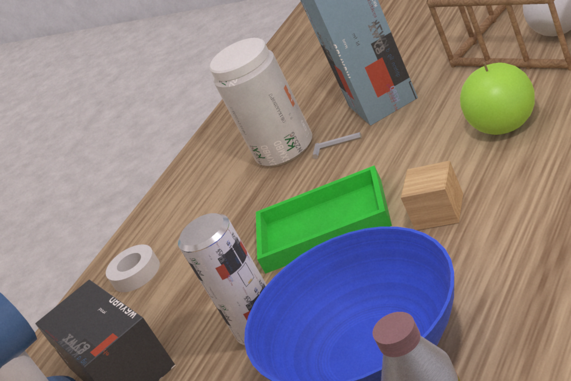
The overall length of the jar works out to 16 centimeters.
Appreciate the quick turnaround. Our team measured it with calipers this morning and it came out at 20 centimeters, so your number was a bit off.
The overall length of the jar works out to 20 centimeters.
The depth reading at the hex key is 149 centimeters.
